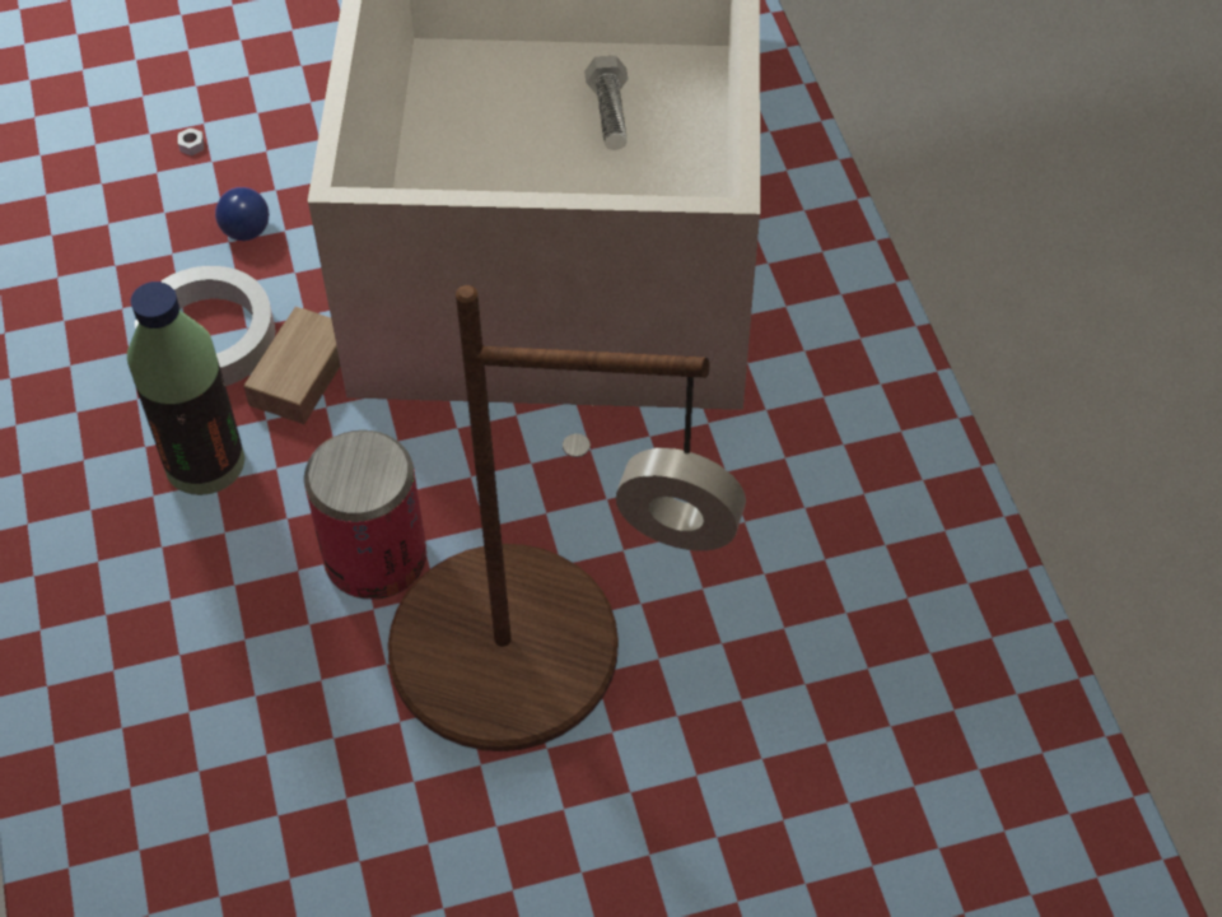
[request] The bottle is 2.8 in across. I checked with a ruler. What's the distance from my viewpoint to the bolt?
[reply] 76.5 in.
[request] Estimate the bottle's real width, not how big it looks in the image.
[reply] 2.8 in.
